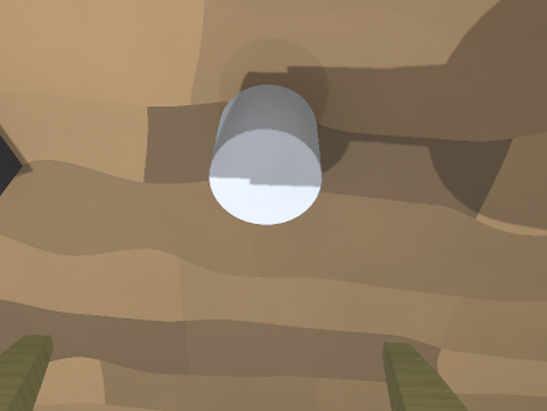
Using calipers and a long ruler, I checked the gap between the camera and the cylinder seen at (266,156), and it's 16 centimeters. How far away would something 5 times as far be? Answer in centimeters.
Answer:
80 centimeters
